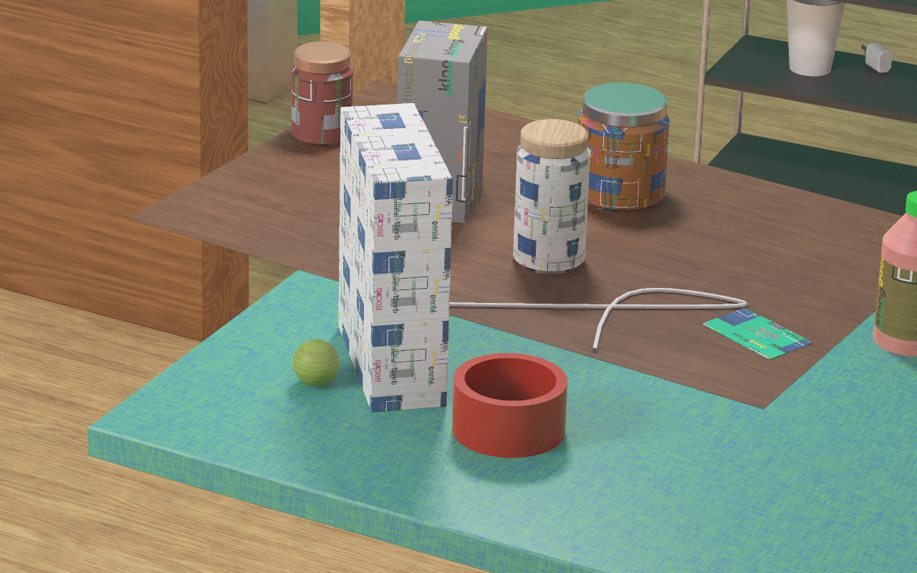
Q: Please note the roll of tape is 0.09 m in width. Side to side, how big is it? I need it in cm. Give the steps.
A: Physical size = 9.0 cm (your figure)
So the width is 9.0 cm.
